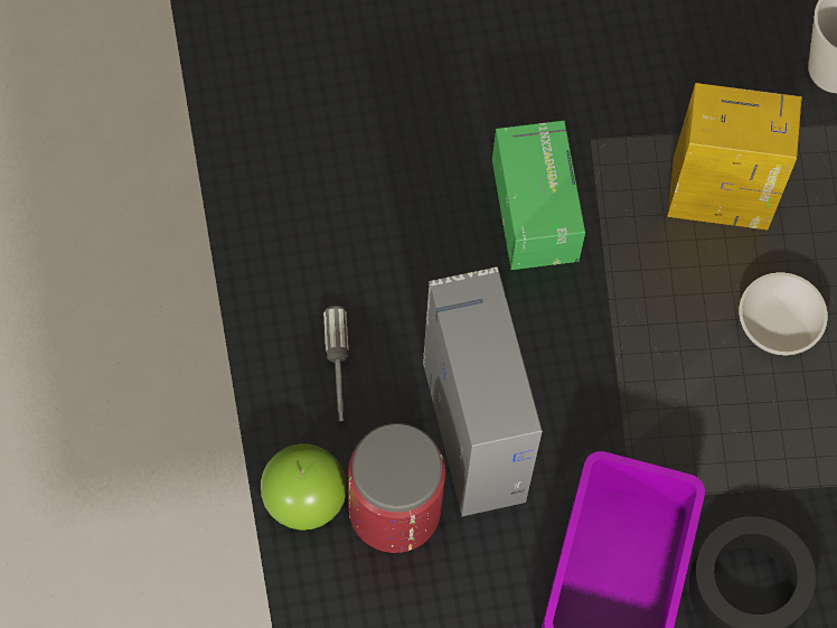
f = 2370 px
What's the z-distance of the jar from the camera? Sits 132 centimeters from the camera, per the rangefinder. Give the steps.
Distance from the camera ≈ 132.0 cm (from the question)
No estimate is needed, so the answer is 132.0 cm.
